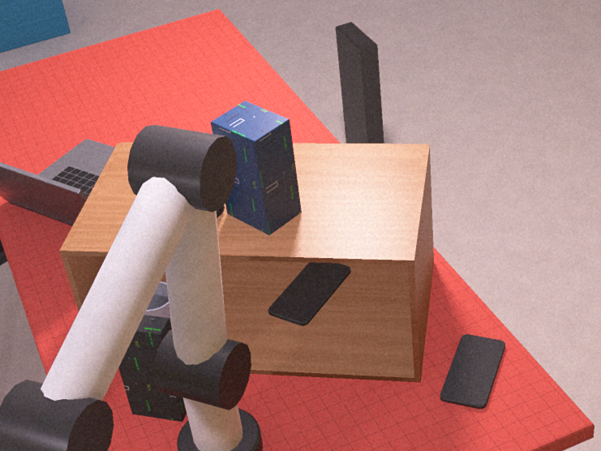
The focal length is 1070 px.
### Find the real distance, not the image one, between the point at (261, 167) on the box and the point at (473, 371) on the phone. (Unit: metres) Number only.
0.45

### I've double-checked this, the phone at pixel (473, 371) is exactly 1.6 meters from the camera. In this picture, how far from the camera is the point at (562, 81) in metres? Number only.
3.54

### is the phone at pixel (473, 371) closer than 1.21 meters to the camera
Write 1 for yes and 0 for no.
0

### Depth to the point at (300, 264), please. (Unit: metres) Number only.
1.84

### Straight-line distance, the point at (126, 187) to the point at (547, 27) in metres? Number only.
2.55

